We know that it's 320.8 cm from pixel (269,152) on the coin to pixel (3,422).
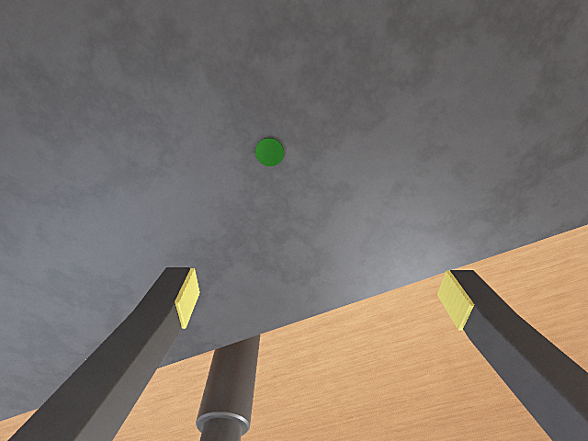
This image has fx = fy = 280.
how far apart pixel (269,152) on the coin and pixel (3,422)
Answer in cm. 320.8 centimeters
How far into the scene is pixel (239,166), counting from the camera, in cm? 30.3 centimeters
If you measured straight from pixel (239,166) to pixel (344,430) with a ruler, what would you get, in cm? 256.4 centimeters
